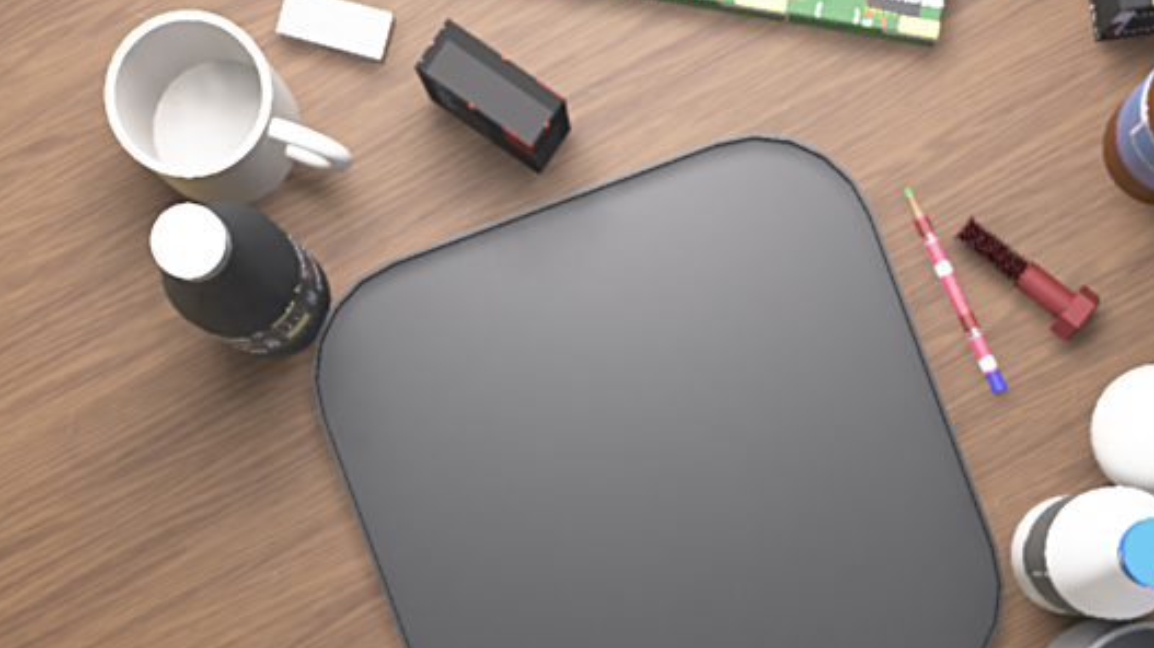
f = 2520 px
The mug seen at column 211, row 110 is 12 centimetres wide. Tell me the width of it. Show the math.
True span ≈ 12.0 cm, as given
So the width is 12.0 cm.
